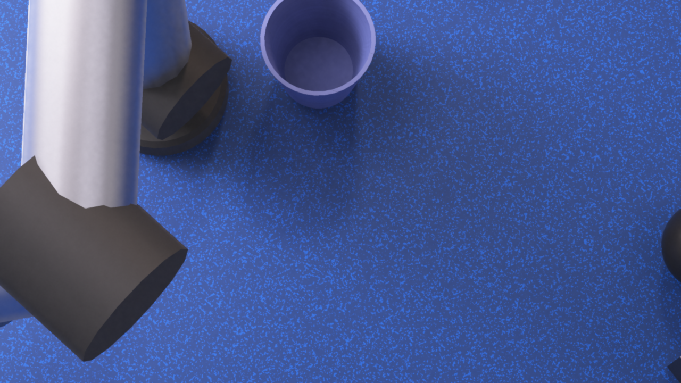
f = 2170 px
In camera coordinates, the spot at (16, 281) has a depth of 1.09 meters.
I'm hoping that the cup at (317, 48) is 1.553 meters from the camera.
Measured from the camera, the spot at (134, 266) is 1.075 meters away.
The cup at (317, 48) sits 1.639 meters from the camera.
